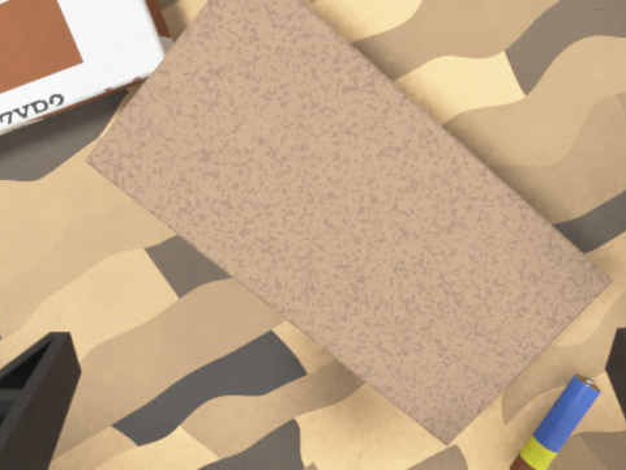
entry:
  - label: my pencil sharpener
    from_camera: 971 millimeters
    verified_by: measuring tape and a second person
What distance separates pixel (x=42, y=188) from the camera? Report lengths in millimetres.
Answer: about 228 millimeters
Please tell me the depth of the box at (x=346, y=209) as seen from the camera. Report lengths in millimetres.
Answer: about 178 millimeters
